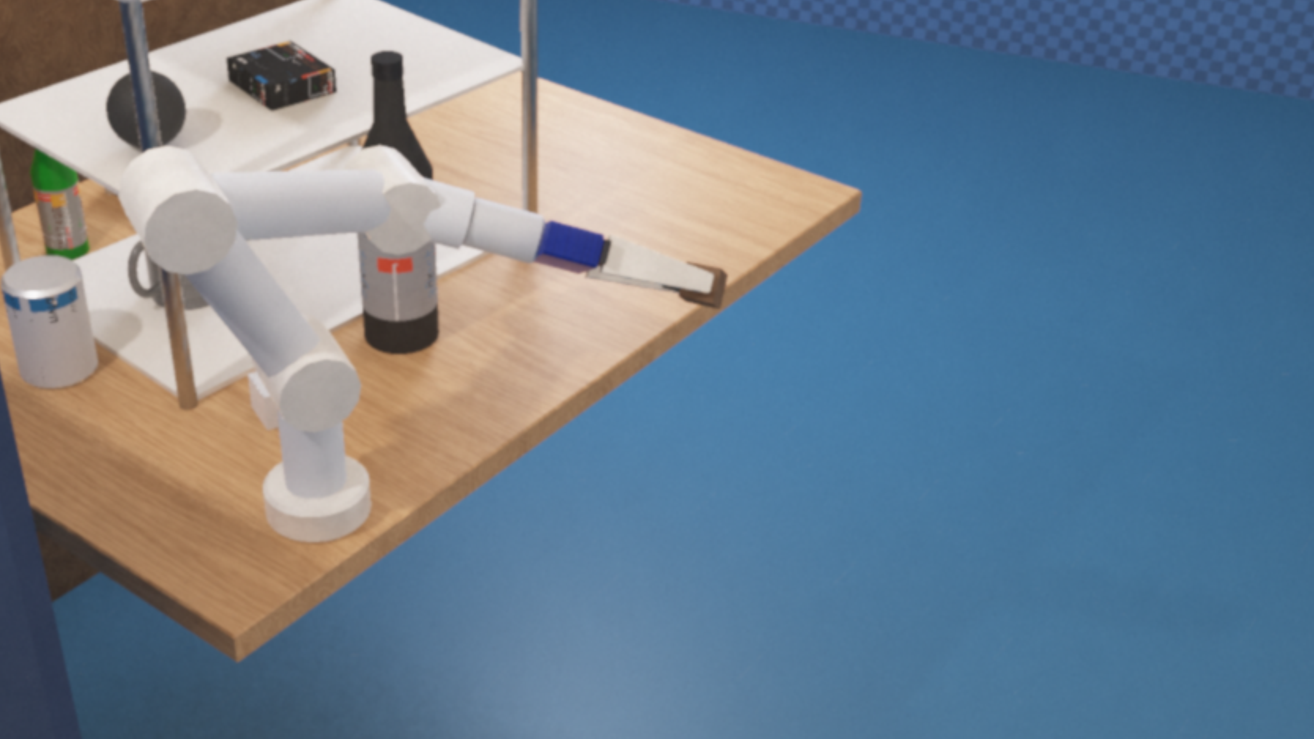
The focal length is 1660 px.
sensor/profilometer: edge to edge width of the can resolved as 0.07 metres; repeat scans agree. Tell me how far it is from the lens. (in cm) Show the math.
Real size ≈ 7.0 cm (your figure)
Edges: (11, 330), (88, 314)
Apparent size = √((88 - 11)² + (330 - 314)²) = 79 px
Distance = focal length × real size / apparent size = 1660 × 7.0 / 79 = 147.1 cm
